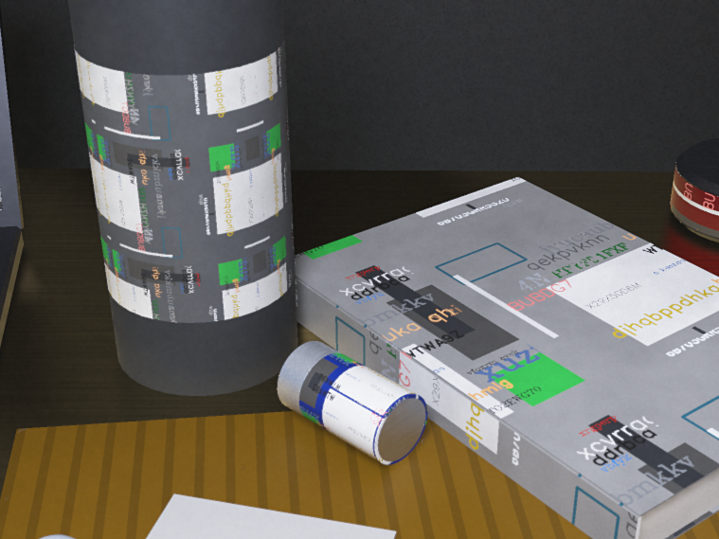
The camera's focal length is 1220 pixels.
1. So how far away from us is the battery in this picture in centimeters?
51.5
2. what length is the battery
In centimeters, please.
6.8
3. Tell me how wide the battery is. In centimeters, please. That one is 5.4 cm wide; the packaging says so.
5.4
